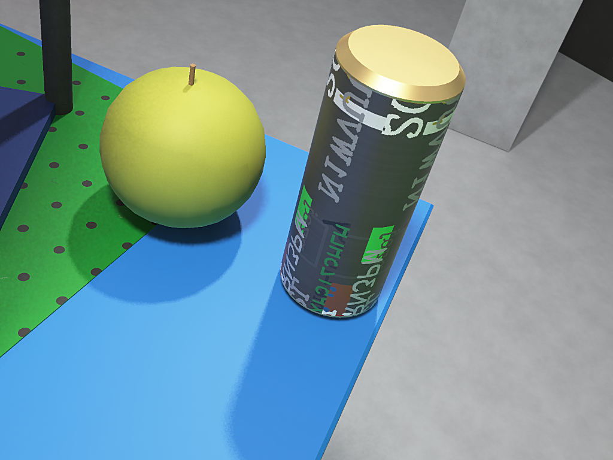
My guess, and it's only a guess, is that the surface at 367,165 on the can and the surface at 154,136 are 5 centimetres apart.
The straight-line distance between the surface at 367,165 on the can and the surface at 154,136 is 10.2 centimetres.
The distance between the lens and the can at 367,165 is 28.3 centimetres.
